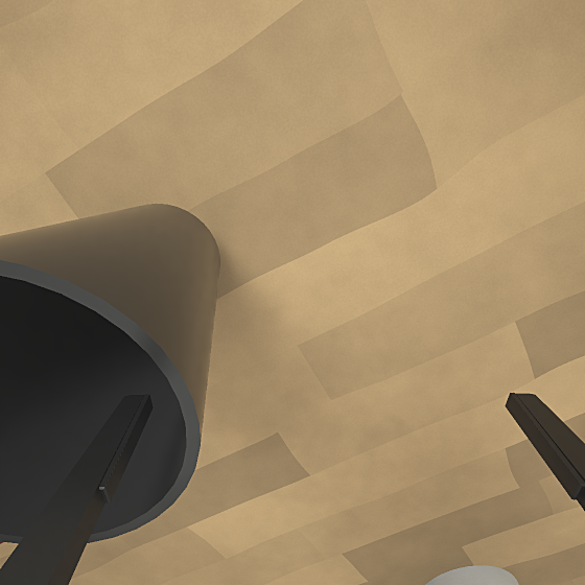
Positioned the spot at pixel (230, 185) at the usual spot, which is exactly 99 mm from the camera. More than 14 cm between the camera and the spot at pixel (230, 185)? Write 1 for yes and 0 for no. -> 0
